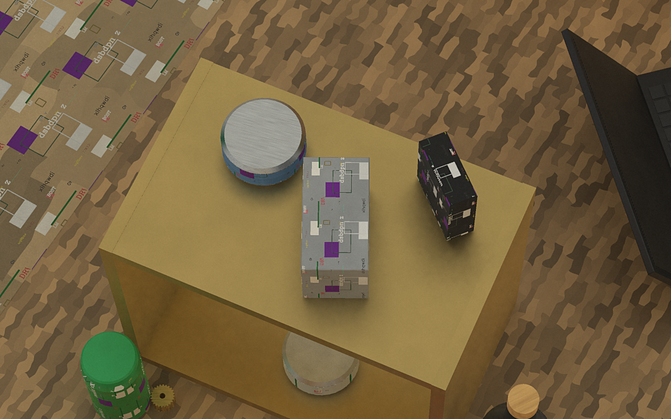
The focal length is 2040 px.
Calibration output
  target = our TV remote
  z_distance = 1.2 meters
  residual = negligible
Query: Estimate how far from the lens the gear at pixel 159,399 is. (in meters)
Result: 2.25 meters
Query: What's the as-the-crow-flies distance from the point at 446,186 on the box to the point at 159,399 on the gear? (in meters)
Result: 0.49 meters
